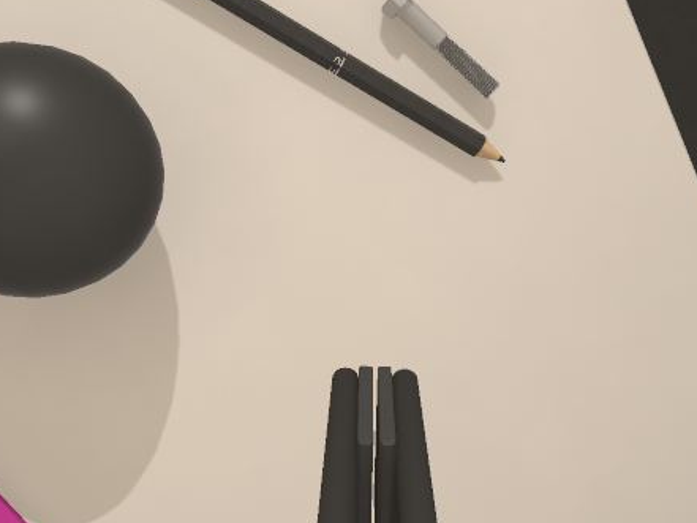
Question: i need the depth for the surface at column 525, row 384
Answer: 203 mm.

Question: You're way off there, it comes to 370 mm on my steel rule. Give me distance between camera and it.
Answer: 370 mm.

